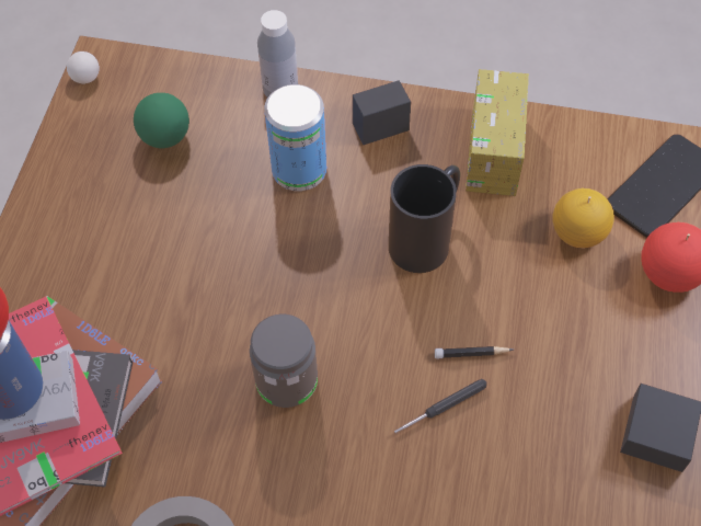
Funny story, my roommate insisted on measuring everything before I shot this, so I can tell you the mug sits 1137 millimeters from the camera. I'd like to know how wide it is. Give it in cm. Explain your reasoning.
Distance ≈ 113.7 cm (as stated)
Opposite edges: (389, 217), (452, 219)
Size in pixels = √((452 - 389)² + (219 - 217)²) = 63 px
Focal length ≈ 1060 px
Actual size = distance · size in pixels / focal length = 113.7 · 63 / 1060 = 6.8 cm
